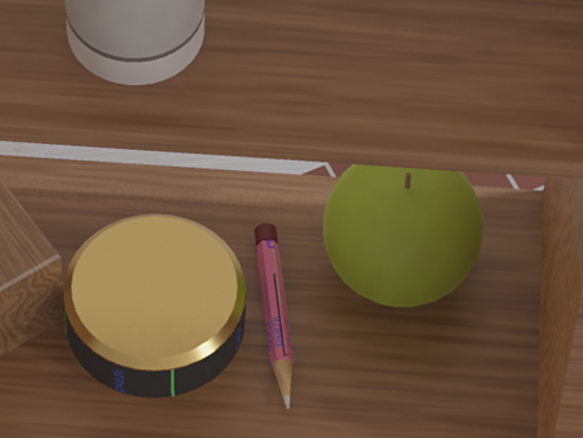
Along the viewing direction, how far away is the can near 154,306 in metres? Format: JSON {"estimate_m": 1.51}
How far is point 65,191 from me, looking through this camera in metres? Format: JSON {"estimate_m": 1.59}
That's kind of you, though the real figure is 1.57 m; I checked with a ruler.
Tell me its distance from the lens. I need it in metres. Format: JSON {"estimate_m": 1.57}
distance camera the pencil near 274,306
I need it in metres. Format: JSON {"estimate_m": 1.53}
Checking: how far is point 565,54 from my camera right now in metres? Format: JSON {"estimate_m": 1.24}
